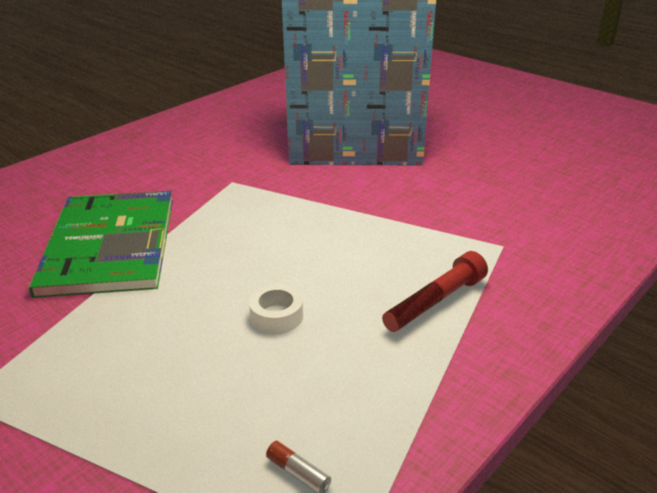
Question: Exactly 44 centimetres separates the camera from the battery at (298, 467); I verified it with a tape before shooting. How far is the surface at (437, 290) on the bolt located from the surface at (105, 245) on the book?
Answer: It comes to 33 centimetres.

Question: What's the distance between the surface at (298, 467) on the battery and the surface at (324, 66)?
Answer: 47 centimetres

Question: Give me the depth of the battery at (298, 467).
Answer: The answer is 44 centimetres.

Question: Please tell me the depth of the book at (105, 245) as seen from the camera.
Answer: The camera is 66 centimetres from the book at (105, 245).

